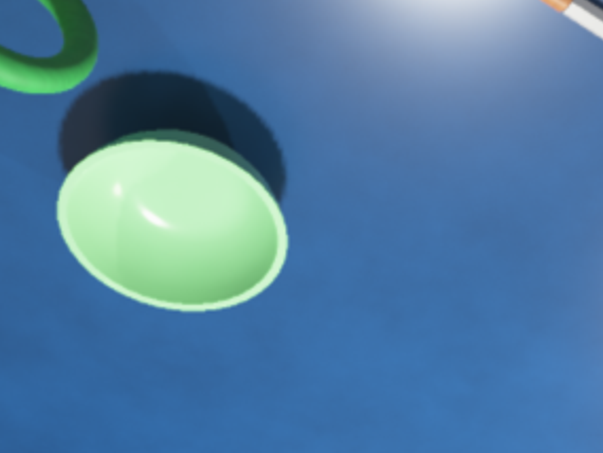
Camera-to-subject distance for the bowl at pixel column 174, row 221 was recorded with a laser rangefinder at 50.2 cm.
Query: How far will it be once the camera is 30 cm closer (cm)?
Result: It works out to 20.2 cm.
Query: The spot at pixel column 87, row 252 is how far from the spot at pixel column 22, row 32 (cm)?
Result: It comes to 10.8 cm.
